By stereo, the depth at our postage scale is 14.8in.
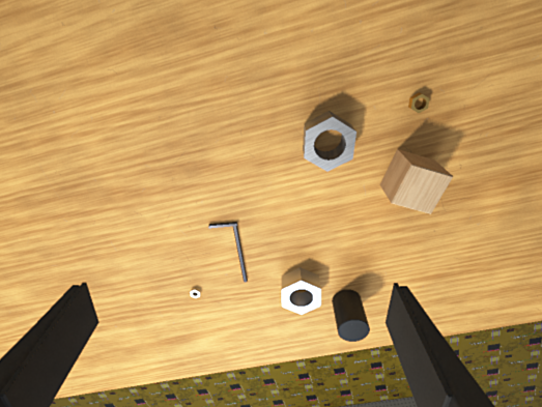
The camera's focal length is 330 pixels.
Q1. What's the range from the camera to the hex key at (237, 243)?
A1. It's roughly 12.7in from the lens.

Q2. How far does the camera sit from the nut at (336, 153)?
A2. Close to 10.5in.

